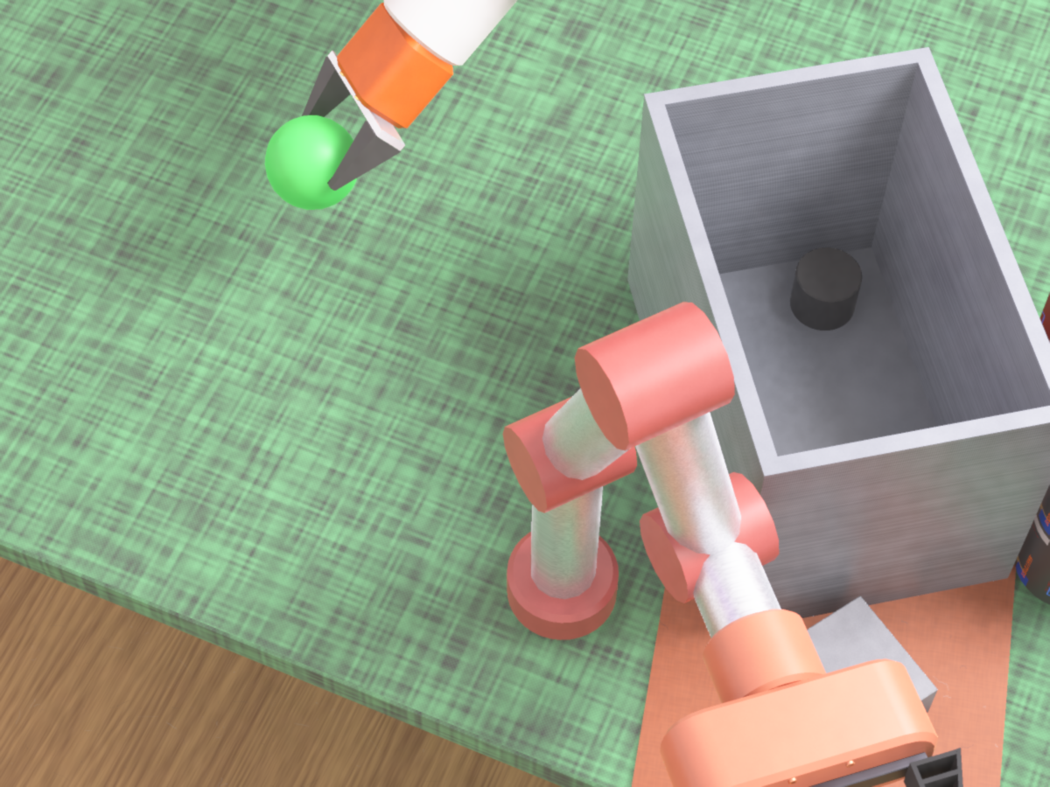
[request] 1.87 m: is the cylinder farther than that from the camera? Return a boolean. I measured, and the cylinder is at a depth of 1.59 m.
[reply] False
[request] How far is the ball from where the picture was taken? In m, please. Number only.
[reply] 1.51
